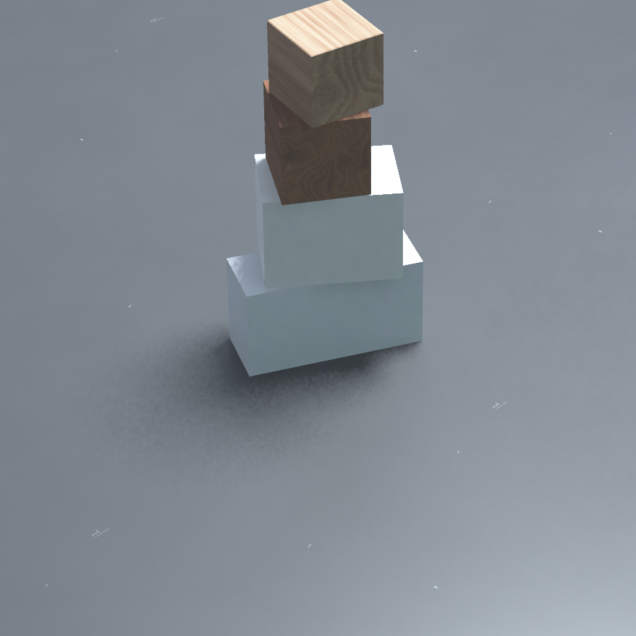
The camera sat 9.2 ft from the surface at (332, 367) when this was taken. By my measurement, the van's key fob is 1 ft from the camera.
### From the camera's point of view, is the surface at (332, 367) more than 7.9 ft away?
yes

